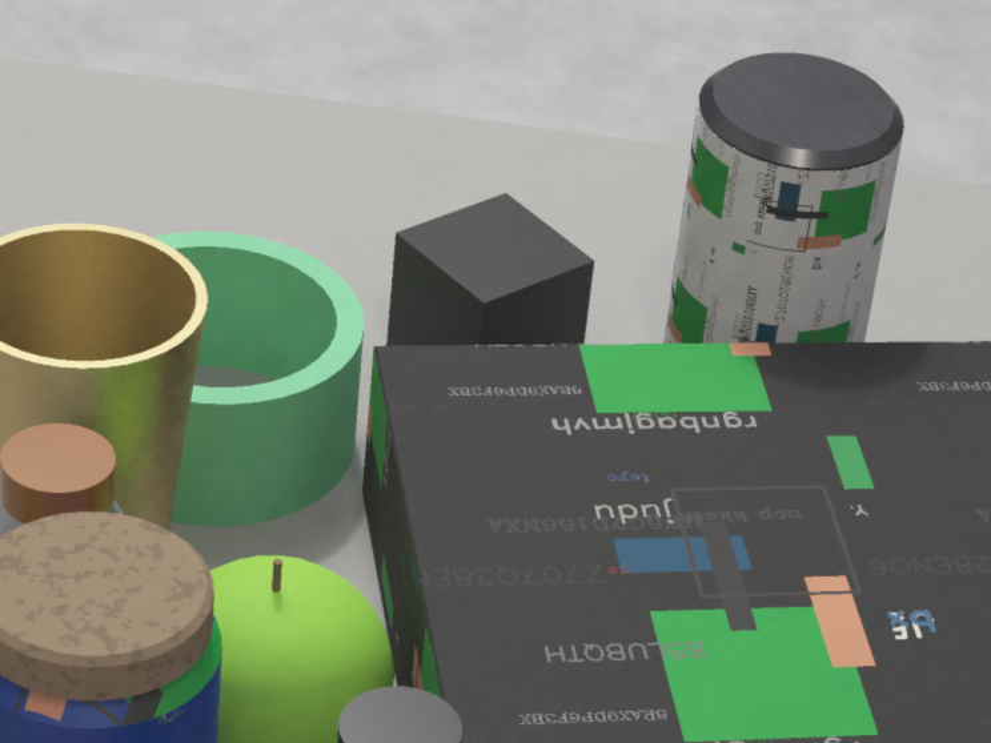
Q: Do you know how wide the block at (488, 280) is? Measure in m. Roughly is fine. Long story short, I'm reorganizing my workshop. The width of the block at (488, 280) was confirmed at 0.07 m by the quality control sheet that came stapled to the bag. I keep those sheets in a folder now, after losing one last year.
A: 0.07 m.
